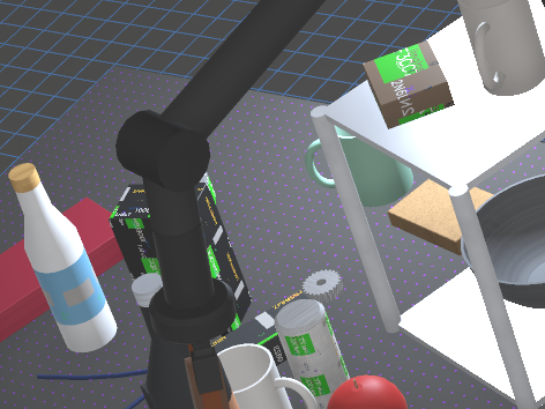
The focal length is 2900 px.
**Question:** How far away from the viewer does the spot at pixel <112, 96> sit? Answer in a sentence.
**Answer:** Relative to the camera, the spot at pixel <112, 96> sits at a depth of 3.61 m.

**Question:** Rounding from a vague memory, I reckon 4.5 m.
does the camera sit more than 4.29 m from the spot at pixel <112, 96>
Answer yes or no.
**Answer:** no

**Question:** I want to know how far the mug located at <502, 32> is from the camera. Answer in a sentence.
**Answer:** The distance between the lens and the mug located at <502, 32> is 2.79 m.

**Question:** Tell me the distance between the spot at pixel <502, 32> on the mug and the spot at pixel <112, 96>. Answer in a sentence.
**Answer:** The direct distance between the spot at pixel <502, 32> on the mug and the spot at pixel <112, 96> works out to 0.92 m.

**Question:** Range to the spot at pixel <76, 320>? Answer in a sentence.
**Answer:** The camera is separated from the spot at pixel <76, 320> by 3.17 m.

